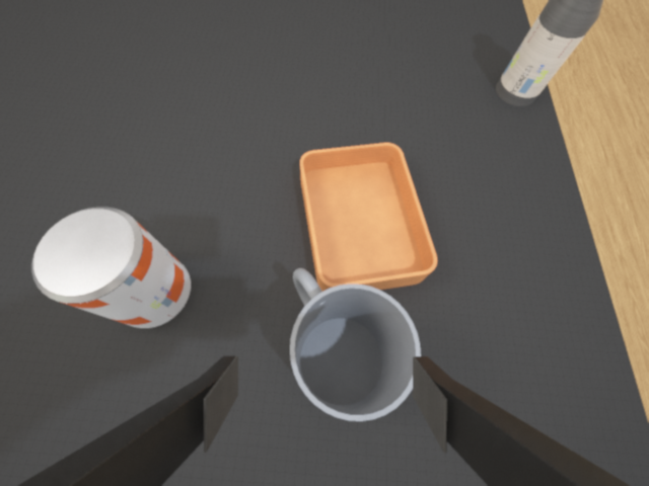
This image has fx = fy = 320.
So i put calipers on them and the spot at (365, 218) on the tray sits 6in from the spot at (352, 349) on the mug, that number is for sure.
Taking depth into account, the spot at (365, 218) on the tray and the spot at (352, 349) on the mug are 6in apart.
